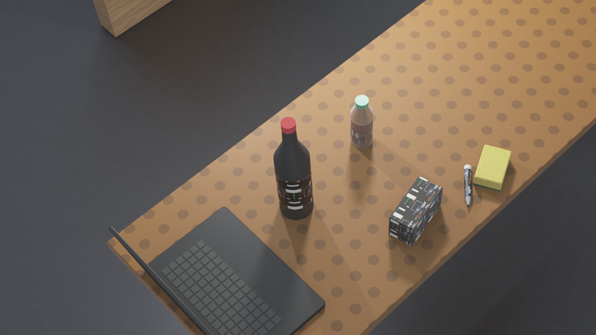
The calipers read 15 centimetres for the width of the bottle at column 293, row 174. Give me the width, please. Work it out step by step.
Actual size ~ 15.0 cm, as given
There's nothing to calculate: the width is 15.0 cm.
